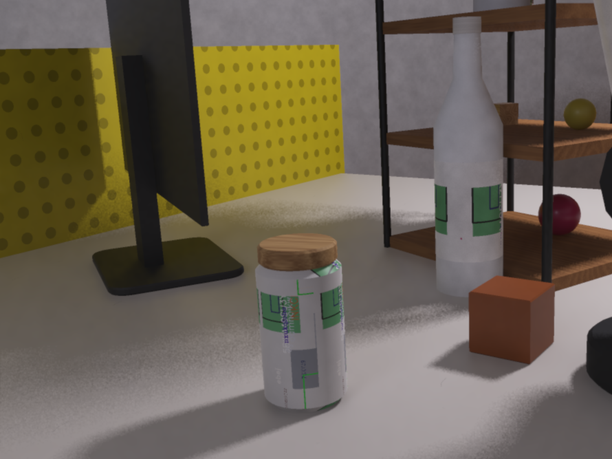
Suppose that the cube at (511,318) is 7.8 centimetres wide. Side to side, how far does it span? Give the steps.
Actual span = 7.8 cm (your figure)
There's nothing to calculate: the width is 7.8 cm.
